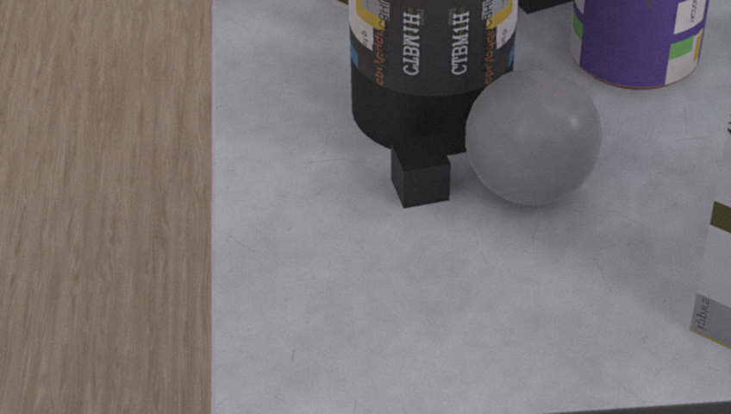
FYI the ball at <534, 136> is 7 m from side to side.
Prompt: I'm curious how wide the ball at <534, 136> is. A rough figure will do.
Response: 7 m can't be right. It looks like about 7 cm.

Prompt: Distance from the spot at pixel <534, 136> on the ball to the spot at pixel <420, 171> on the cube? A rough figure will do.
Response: about 6 cm

